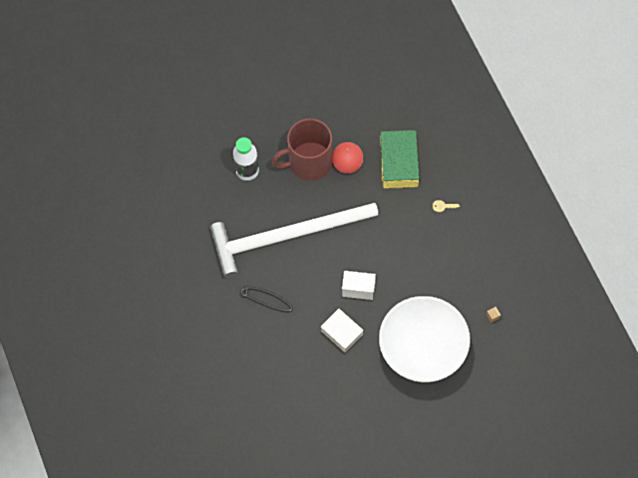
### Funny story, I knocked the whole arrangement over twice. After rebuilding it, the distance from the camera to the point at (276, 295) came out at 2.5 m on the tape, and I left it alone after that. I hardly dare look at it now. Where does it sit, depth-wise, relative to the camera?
2.5 m.

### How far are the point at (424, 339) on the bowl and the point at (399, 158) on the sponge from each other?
0.33 m.

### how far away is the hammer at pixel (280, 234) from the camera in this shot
2.53 m.

